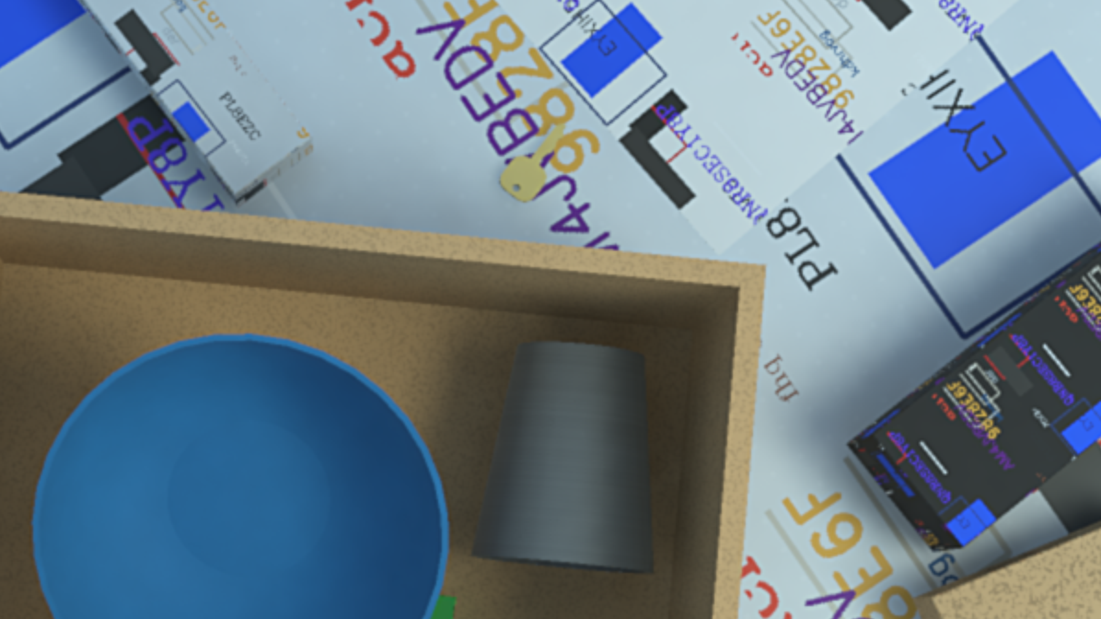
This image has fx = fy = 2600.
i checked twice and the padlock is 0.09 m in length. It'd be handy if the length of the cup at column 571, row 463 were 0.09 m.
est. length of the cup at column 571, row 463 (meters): 0.11
